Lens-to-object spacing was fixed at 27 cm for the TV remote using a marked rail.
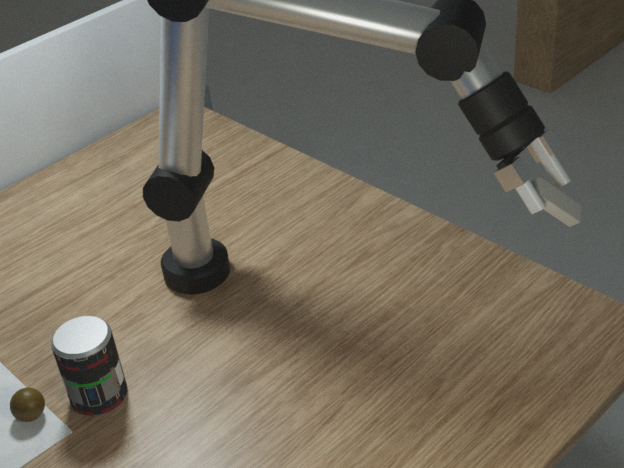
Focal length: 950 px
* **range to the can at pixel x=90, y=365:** 115.1 cm
